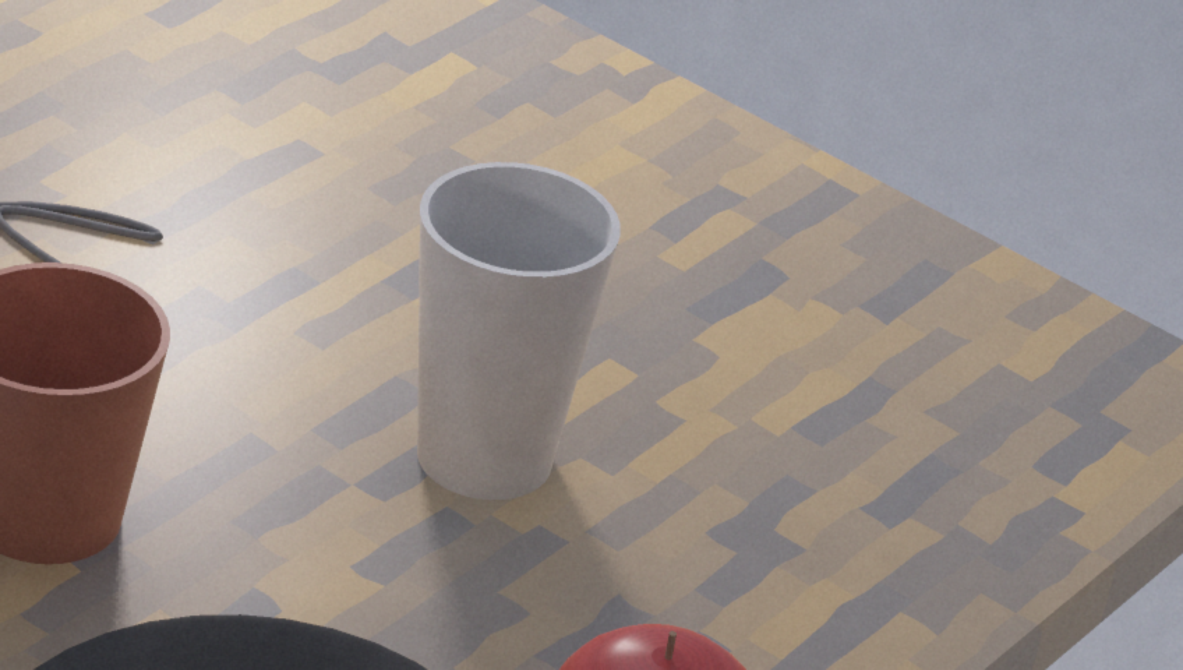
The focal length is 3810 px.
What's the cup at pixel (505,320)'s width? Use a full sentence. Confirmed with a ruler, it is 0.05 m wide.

Width-wise, the cup at pixel (505,320) comes in at 0.05 m.

